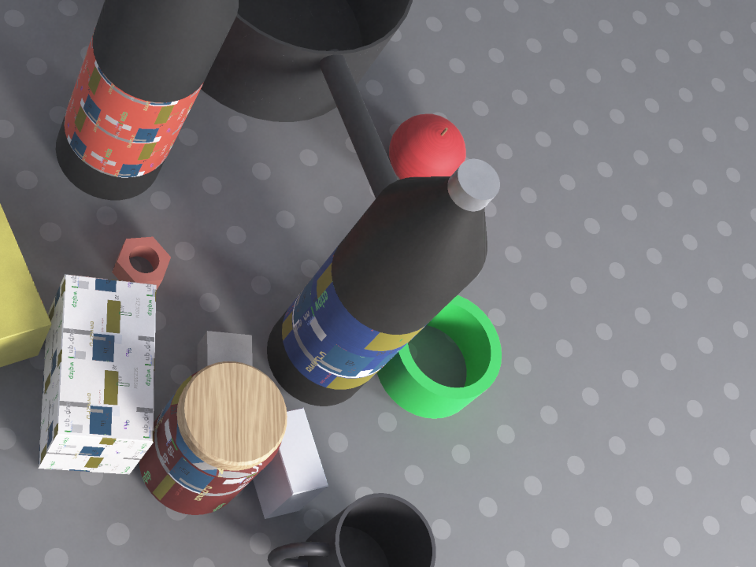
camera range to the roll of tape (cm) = 117.4
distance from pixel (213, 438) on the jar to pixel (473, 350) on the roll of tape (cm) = 30.8
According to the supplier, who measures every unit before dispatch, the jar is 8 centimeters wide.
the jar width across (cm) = 8
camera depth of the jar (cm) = 94
